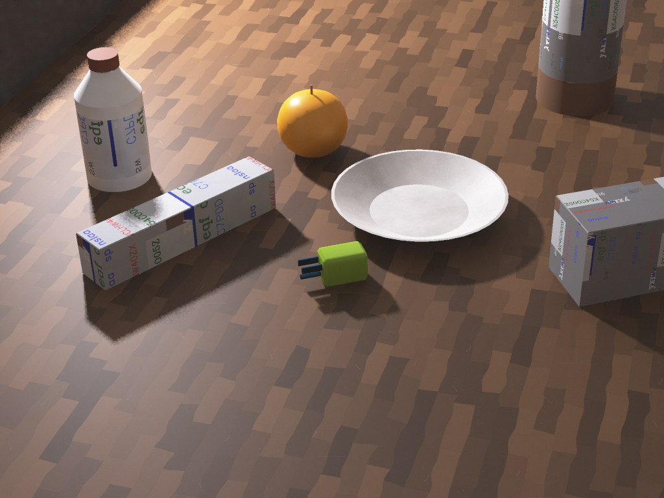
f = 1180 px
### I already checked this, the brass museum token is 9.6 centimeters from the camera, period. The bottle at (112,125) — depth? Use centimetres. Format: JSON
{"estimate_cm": 115.9}

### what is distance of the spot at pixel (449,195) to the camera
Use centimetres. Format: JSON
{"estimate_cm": 117.4}

